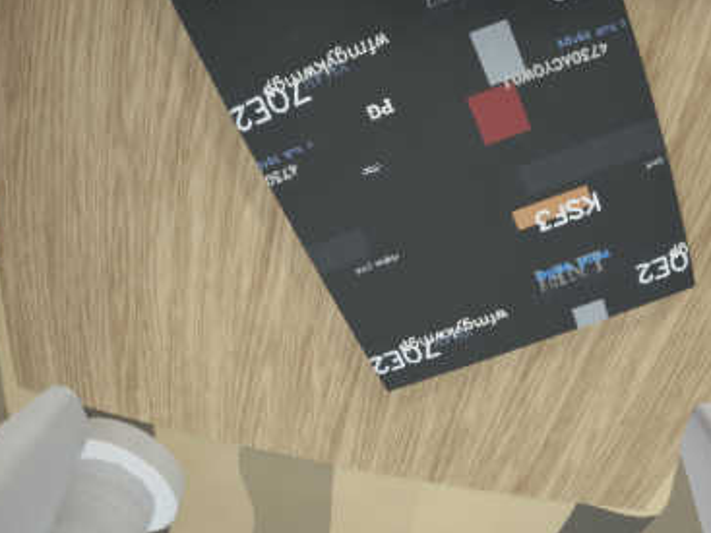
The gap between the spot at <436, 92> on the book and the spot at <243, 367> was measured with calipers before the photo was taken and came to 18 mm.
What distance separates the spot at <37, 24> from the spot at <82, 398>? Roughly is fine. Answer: 22cm
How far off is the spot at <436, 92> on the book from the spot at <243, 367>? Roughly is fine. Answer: It looks closer to 18cm, so I'd double-check that 18 mm.
